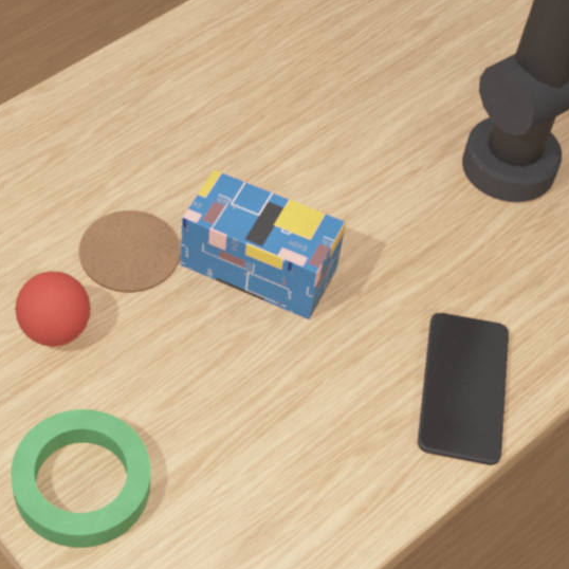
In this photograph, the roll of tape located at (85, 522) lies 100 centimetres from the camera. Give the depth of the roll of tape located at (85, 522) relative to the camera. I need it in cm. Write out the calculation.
Depth = 100.0 cm (from the question)
So the depth is 100.0 cm.
